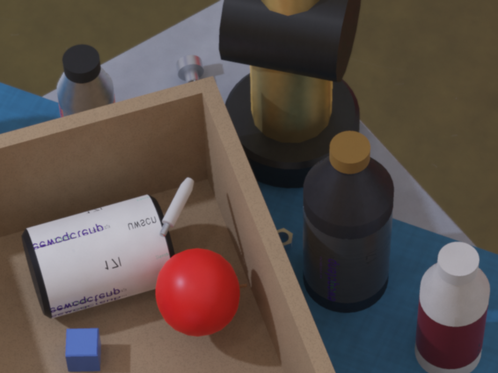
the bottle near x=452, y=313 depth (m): 1.52
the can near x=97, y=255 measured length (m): 0.11
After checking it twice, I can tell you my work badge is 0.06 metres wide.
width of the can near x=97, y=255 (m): 0.07
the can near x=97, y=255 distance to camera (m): 1.59
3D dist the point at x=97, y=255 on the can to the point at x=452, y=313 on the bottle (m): 0.28
